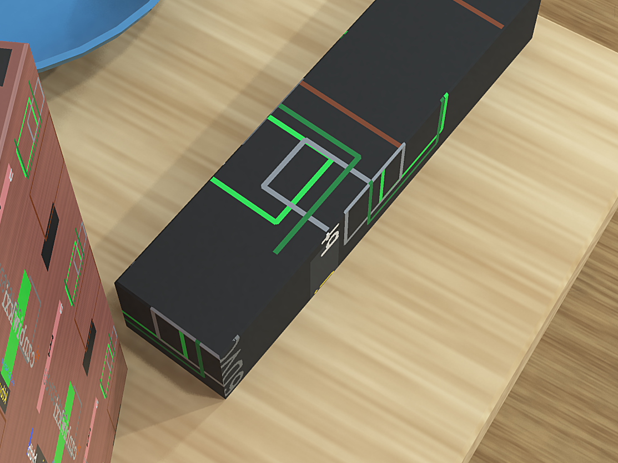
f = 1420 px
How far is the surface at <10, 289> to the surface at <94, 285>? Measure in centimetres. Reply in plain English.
9.8cm

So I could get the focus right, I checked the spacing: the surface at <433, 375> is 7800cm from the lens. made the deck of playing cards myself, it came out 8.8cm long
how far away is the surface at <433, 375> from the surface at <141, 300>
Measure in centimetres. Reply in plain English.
About 10.7cm.

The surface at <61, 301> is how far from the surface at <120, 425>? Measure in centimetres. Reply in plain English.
approx 11.7cm

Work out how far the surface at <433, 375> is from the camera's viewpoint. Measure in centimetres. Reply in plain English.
I think there's been a mix-up: it looks like 49.8cm, not 7800cm.

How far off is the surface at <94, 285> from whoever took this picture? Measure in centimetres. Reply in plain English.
Roughly 42.6cm.

